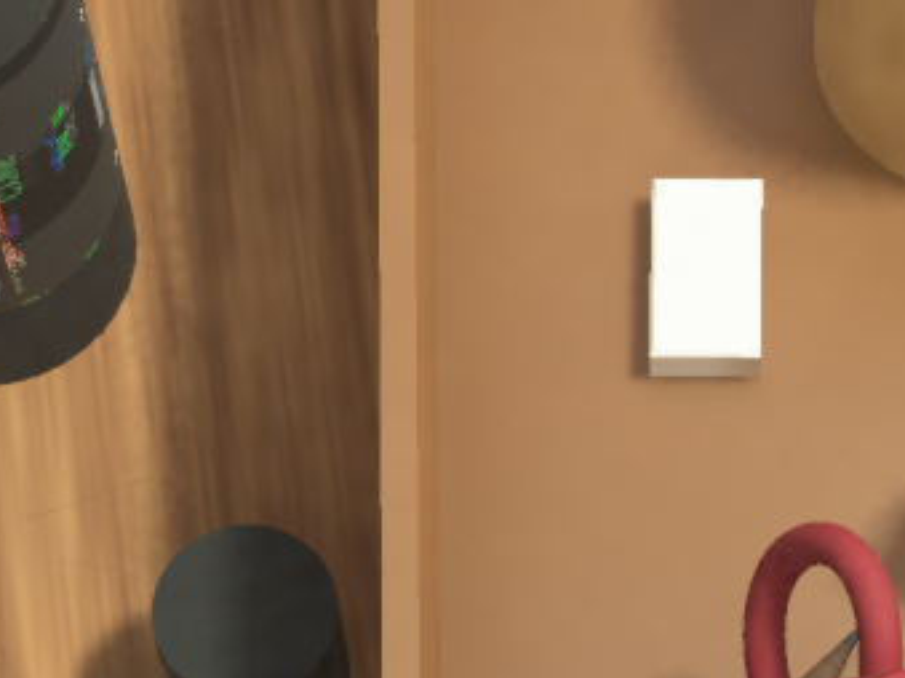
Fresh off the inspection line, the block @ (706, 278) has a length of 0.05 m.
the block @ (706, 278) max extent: 0.05 m.
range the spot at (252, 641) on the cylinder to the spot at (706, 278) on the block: 0.15 m.
